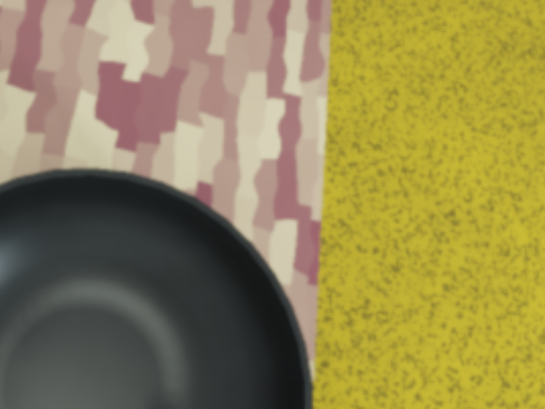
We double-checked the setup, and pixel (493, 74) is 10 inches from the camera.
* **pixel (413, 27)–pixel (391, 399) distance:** 6 inches.
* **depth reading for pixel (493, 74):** 10 inches.
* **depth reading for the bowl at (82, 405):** 6 inches.
